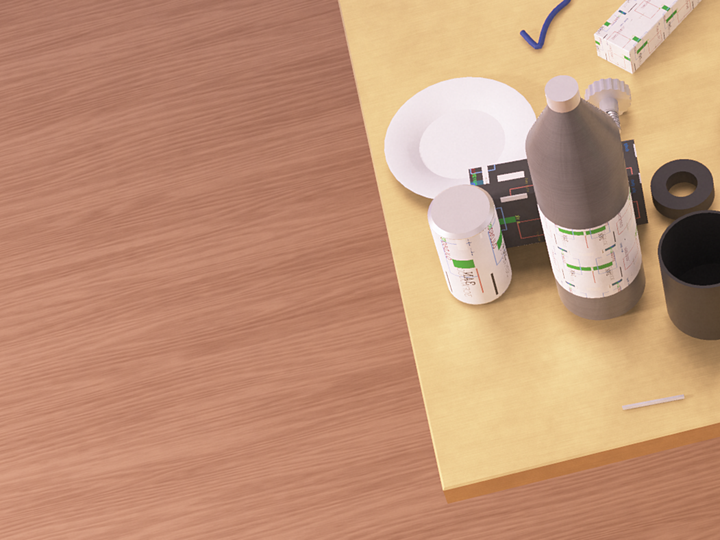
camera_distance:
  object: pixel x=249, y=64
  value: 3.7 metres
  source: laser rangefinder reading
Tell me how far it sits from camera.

3.7 metres.

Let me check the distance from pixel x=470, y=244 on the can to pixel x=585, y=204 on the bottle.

0.15 metres.

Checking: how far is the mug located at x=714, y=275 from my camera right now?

2.26 metres.

